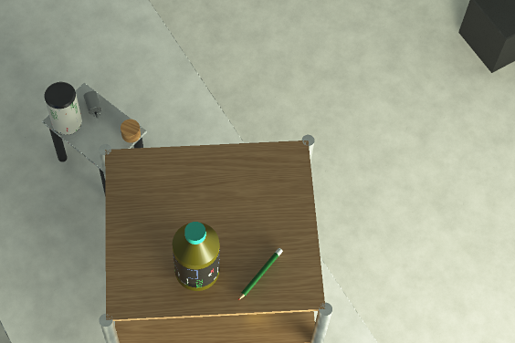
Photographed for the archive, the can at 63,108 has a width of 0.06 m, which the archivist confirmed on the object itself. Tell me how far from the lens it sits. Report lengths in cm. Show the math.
True span ~ 6.0 cm (from the question)
Edges: (48, 111), (78, 104)
Apparent span = sqrt((78 - 48)**2 + (111 - 104)**2) = 31 px
Focal length ~ 1060 px
Depth = focal length * true span / apparent span = 1060 * 6.0 / 31 = 205.2 cm
